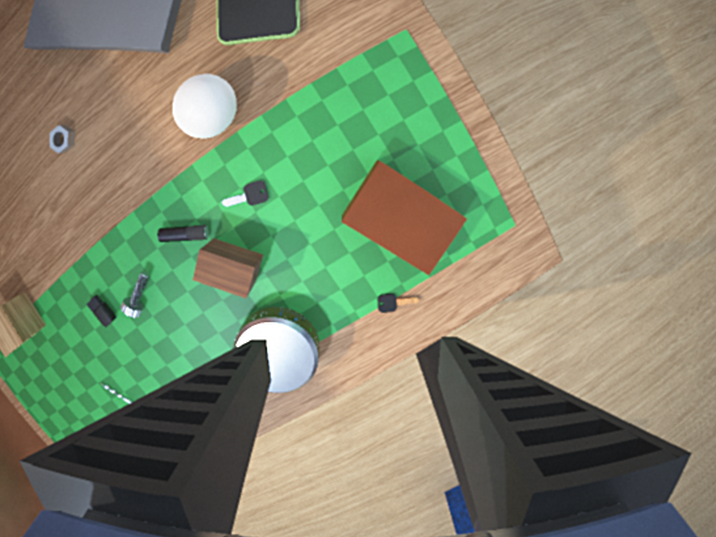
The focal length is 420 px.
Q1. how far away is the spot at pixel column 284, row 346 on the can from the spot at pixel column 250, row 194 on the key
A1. 146 millimeters

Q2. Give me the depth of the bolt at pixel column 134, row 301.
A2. 387 millimeters

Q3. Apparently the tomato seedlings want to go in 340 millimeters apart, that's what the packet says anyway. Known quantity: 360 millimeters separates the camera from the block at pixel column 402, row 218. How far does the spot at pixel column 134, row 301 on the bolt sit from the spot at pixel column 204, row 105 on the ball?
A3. 216 millimeters

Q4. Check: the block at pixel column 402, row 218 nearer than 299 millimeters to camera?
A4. No

